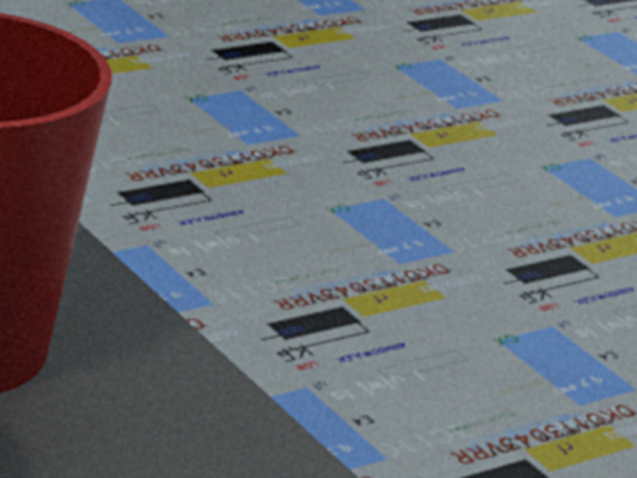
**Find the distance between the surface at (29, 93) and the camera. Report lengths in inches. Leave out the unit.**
25.4

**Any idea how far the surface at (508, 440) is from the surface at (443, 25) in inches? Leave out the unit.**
36.2

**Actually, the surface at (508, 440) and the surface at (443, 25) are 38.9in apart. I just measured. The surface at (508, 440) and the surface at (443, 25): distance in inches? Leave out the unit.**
38.9

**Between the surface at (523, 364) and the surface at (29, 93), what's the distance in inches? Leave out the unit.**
60.2

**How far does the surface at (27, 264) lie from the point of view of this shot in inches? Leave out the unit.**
25.8

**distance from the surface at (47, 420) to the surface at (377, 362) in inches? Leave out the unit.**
58.9

